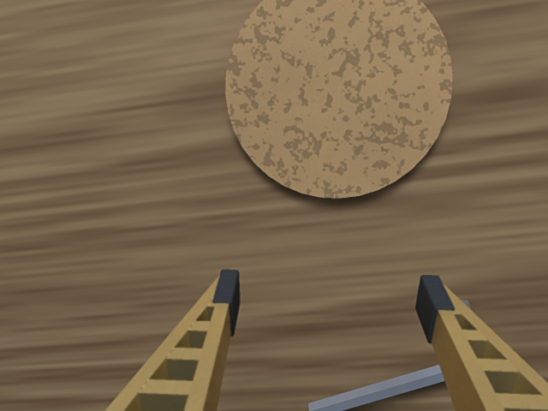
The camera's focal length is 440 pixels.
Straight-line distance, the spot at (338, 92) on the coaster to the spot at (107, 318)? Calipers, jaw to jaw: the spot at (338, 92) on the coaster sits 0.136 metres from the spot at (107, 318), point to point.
I get 0.136 metres.
